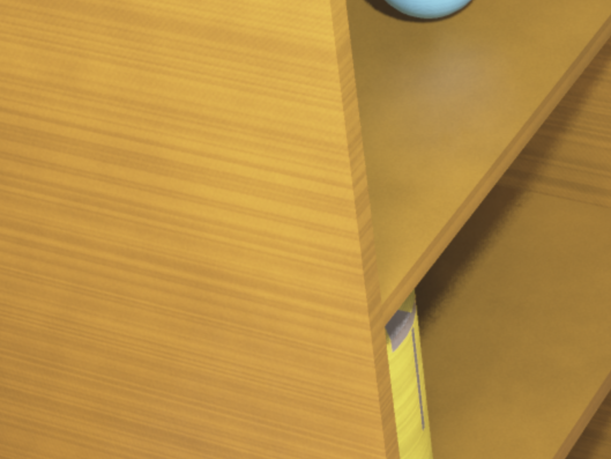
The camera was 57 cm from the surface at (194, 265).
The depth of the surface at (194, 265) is 57 cm.
